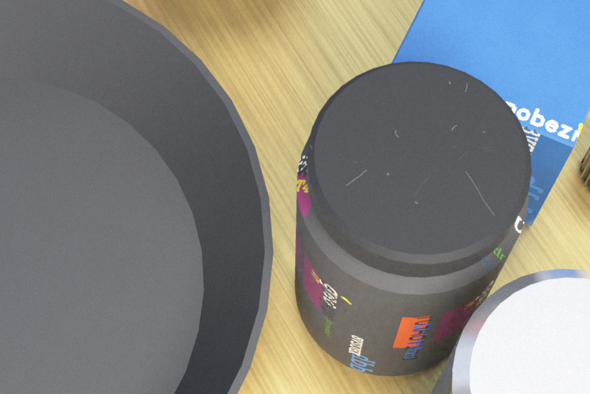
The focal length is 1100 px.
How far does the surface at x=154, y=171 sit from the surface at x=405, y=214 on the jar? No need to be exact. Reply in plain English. Between the surface at x=405, y=214 on the jar and the surface at x=154, y=171, the distance is 16 centimetres.
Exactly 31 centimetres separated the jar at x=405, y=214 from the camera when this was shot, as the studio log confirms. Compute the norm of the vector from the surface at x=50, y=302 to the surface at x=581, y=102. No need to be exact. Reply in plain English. The segment joining the surface at x=50, y=302 and the surface at x=581, y=102 has a length of 21 centimetres.
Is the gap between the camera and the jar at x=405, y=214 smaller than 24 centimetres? No.
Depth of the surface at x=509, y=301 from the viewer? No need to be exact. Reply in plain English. Relative to the camera, the surface at x=509, y=301 sits at a depth of 30 centimetres.
